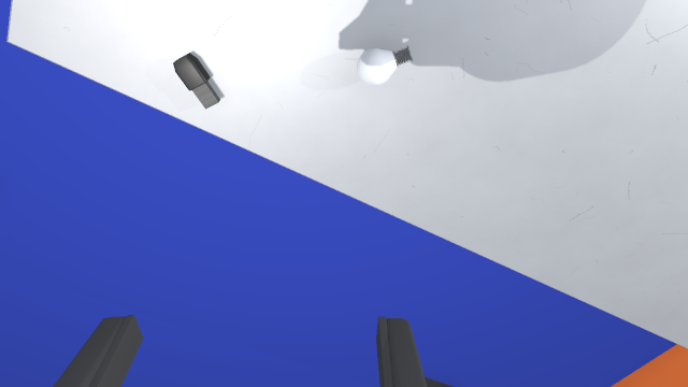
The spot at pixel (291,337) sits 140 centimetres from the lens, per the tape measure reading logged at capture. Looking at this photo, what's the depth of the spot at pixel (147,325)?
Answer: About 136 centimetres.
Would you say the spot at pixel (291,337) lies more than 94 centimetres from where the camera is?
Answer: Yes.
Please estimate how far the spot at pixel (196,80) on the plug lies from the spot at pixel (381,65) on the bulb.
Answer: About 11 centimetres.
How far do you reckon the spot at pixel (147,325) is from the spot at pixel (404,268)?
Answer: About 83 centimetres.
